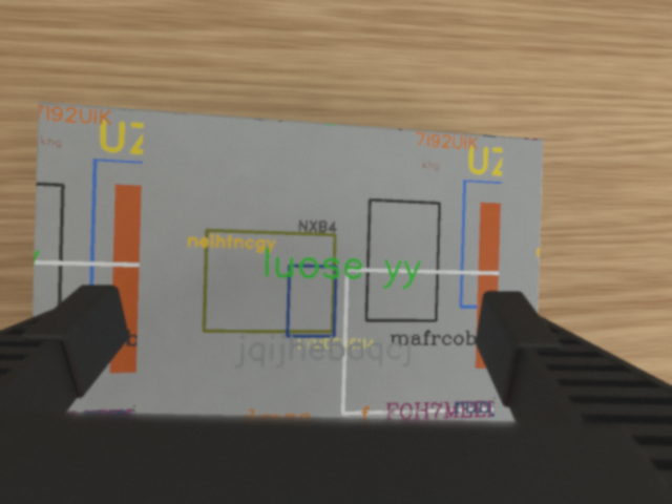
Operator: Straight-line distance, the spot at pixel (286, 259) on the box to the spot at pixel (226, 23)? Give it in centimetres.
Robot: 8.8 cm.
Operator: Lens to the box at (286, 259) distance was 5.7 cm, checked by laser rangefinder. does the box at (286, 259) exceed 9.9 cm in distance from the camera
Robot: No.
